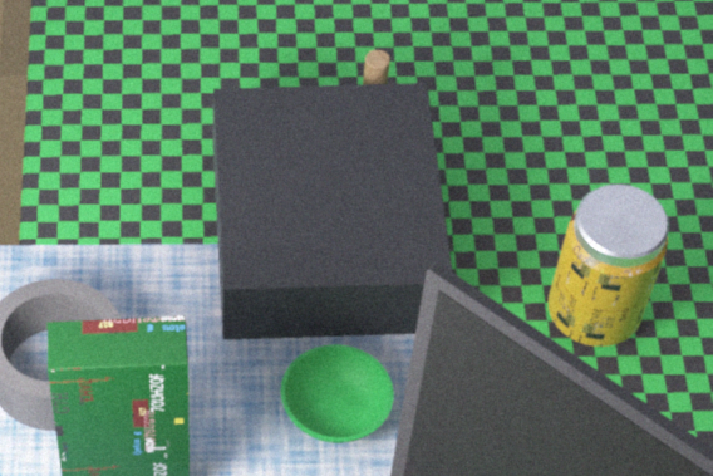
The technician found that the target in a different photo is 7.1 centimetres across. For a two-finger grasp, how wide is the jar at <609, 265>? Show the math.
Depth: about 133.7 cm
Endpoints: (563, 248), (655, 281)
Size in pixels = sqrt((655 - 563)^2 + (281 - 248)^2) = 98 px
Focal length: about 1850 px
Physical size = depth * size in pixels / focal length = 133.7 * 98 / 1850 = 7.1 cm
